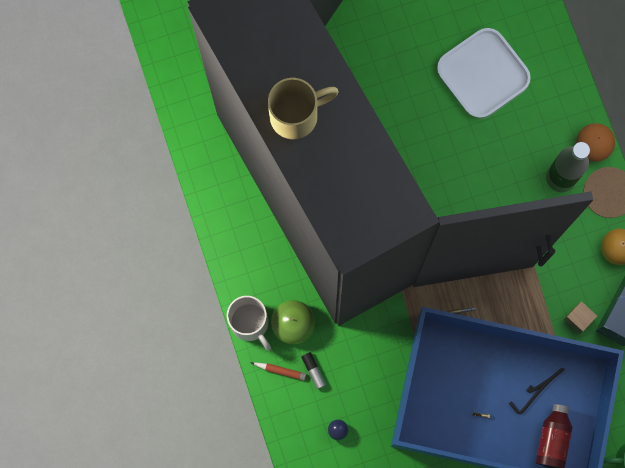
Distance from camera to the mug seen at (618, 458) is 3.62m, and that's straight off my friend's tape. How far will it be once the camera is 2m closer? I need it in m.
1.62
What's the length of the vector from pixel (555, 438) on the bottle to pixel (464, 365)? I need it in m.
0.29
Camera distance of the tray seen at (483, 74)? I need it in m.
3.88
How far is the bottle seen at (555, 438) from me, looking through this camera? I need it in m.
3.64
